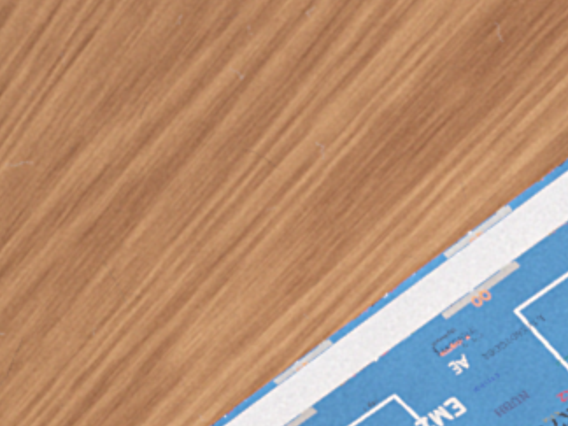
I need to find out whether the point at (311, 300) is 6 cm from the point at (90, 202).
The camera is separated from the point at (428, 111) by 18.9 cm.
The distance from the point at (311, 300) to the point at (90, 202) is 5.5 cm.
